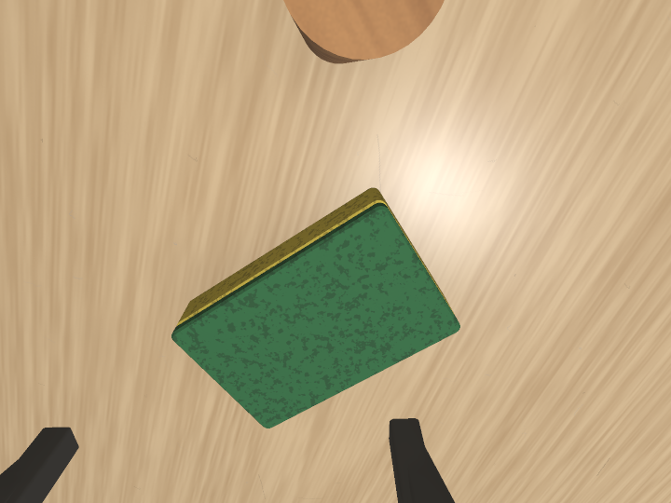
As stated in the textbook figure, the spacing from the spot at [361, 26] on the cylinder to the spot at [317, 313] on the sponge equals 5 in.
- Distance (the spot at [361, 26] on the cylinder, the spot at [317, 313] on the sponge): 5 in
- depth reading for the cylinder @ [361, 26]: 3 in
